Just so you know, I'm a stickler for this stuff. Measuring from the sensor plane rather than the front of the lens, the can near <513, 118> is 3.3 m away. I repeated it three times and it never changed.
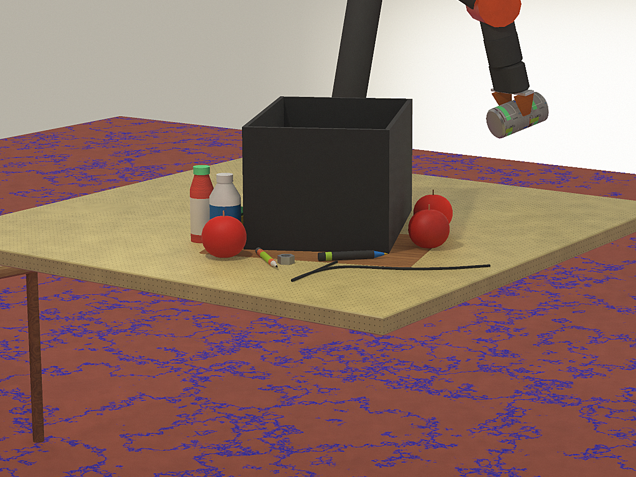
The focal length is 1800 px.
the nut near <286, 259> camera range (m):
2.7
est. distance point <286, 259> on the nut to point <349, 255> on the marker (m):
0.1
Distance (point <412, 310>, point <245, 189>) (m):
0.44
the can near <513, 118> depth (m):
3.3
